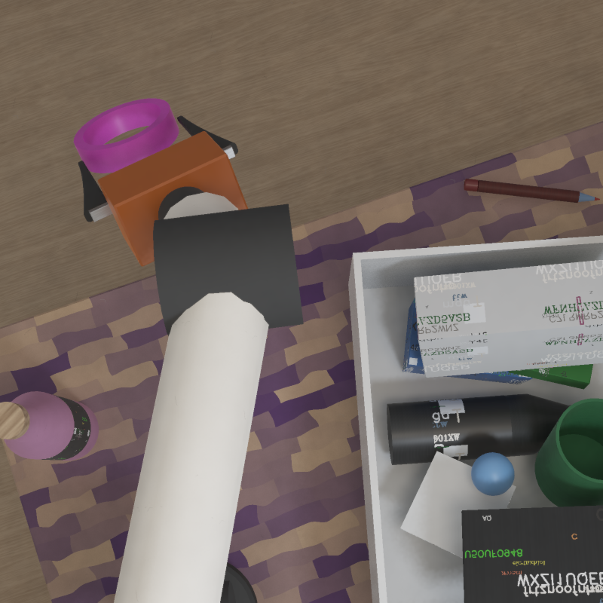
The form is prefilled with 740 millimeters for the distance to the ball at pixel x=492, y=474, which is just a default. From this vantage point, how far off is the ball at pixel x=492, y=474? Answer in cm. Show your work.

True span ≈ 3.8 cm
Opposite edges: (477, 458), (507, 489)
Apparent span = √((507 - 477)² + (489 - 458)²) = 43 px
Focal length ≈ 1130 px
Distance from the camera = focal length × true span / apparent span = 1130 × 3.8 / 43 = 99.9 cm
